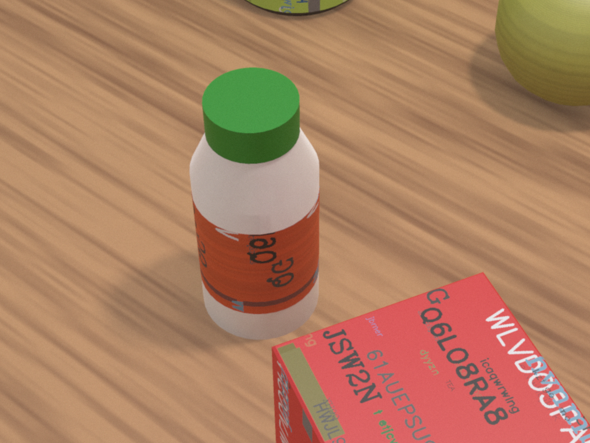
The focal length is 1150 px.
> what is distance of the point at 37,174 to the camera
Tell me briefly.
About 0.47 m from the camera.
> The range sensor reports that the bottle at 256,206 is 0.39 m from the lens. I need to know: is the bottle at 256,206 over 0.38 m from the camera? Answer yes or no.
yes
